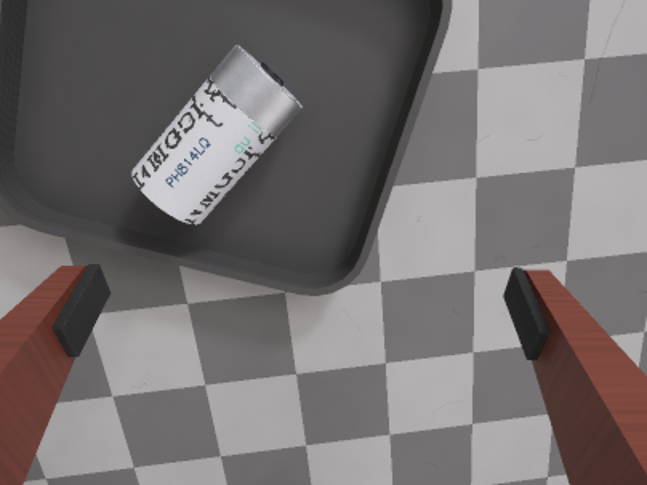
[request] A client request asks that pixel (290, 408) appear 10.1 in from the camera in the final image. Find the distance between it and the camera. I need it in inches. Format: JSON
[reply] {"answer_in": 8.1}
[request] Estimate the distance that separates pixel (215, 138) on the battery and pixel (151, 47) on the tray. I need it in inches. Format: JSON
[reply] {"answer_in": 1.7}
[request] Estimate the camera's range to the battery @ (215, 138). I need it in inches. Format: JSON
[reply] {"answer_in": 5.5}
